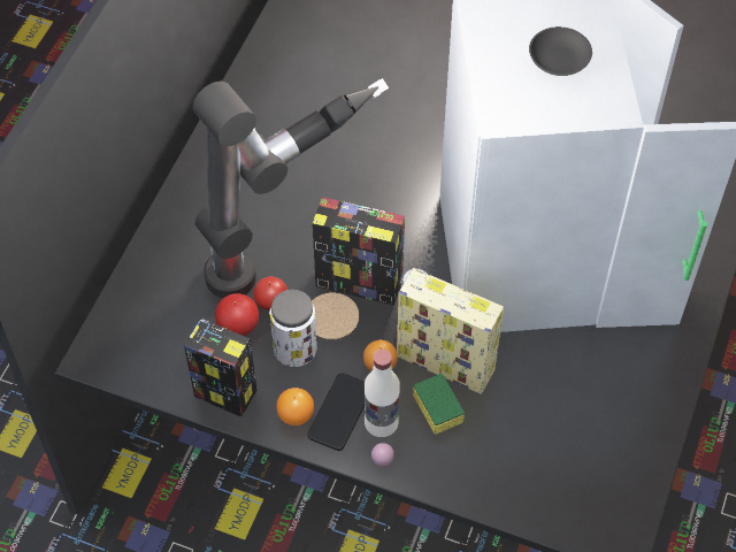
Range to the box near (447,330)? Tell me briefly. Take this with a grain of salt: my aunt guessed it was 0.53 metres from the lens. The depth at the box near (447,330) is 2.55 metres.
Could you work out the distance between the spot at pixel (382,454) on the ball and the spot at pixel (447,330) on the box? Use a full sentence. A straight line from the spot at pixel (382,454) on the ball to the spot at pixel (447,330) on the box would be 0.24 metres long.
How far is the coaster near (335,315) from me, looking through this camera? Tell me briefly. The depth at the coaster near (335,315) is 2.76 metres.
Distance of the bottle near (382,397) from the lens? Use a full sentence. Along the camera's viewing axis, the bottle near (382,397) is 2.5 metres out.
